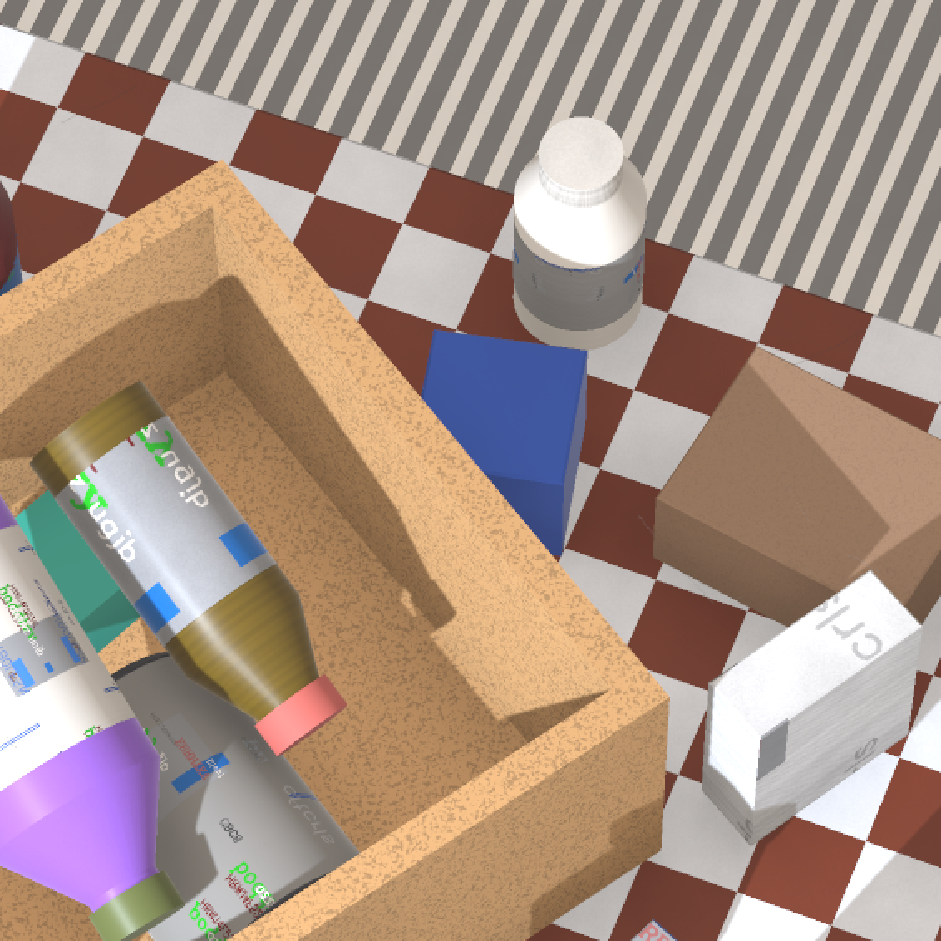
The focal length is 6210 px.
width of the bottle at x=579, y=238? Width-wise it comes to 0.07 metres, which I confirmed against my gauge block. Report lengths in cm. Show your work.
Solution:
Actual span: about 7.0 cm (your figure)
No estimate is needed, so the answer is 7.0 cm.
